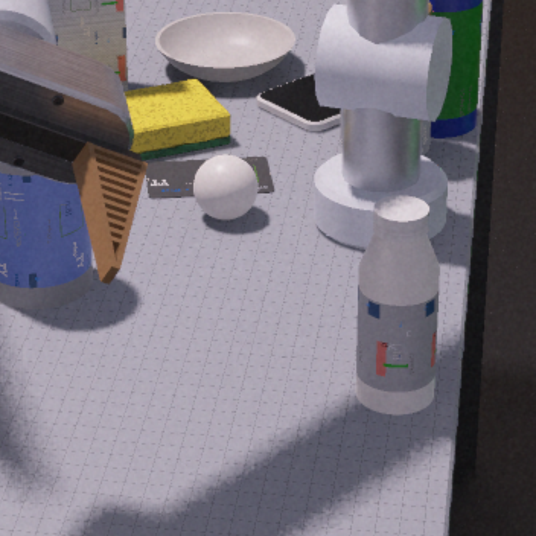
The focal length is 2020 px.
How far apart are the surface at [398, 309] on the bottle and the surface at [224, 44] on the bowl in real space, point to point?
approx 521 millimetres
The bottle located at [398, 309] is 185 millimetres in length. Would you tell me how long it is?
Based on your figure, 185 millimetres.
